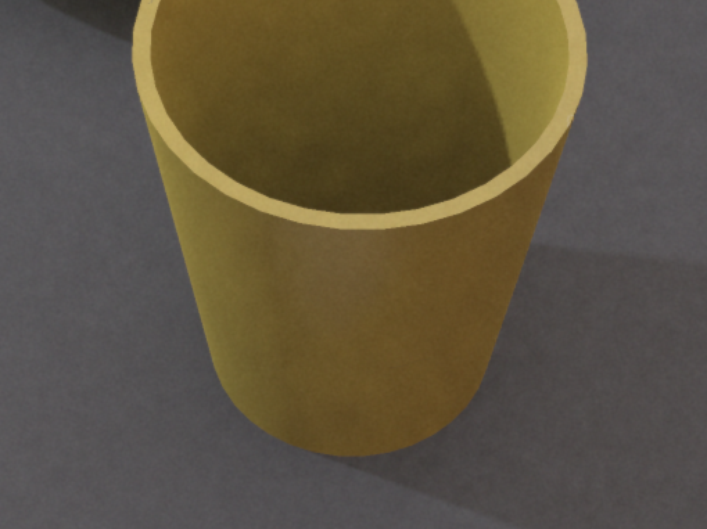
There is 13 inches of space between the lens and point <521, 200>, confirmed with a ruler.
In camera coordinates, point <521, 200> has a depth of 13 inches.
